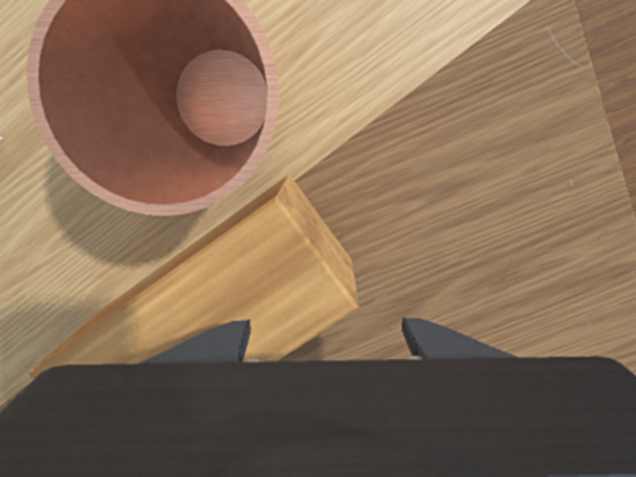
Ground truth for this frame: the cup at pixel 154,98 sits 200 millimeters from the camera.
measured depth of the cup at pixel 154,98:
200 millimeters
